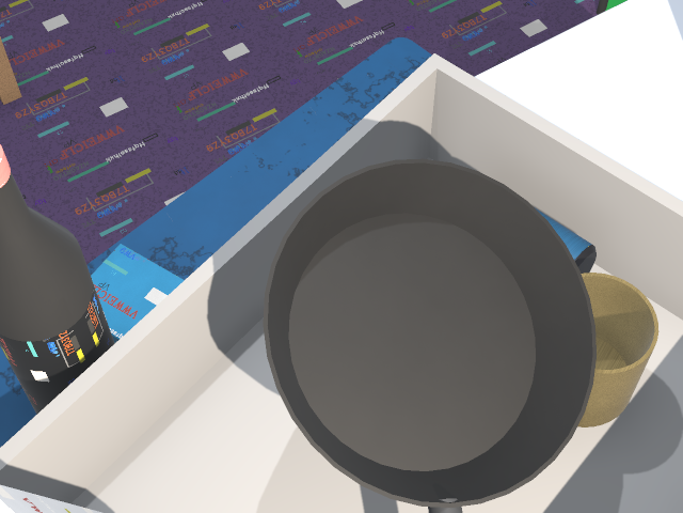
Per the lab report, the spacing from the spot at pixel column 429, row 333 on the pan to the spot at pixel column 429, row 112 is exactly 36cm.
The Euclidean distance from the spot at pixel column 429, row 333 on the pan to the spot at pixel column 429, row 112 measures 36cm.
